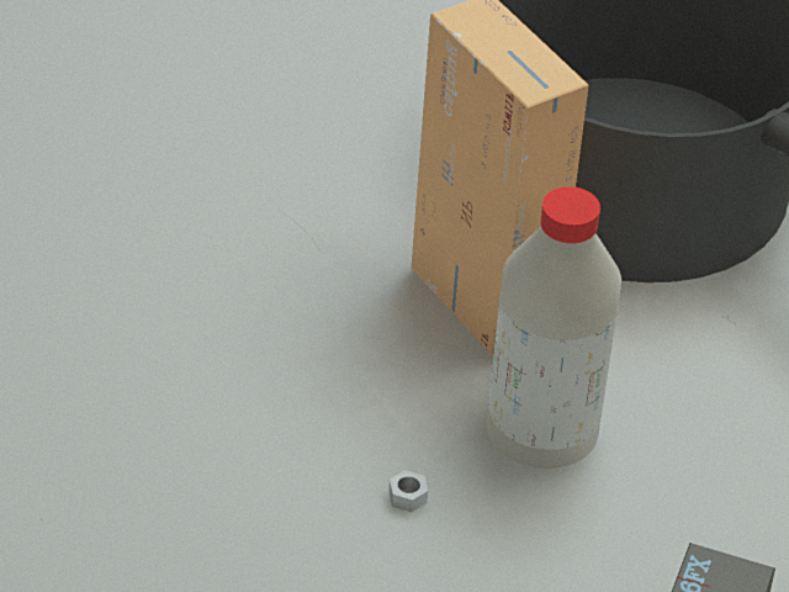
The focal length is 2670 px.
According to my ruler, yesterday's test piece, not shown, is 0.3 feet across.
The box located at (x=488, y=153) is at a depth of 4.8 feet.
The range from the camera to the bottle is 4.6 feet.
